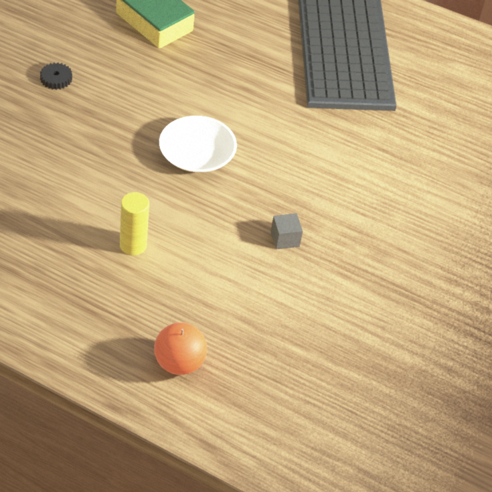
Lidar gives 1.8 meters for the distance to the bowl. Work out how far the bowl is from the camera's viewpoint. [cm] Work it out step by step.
Distance from the camera ≈ 180.0 cm (given)
No estimate is needed, so the answer is 180.0 cm.
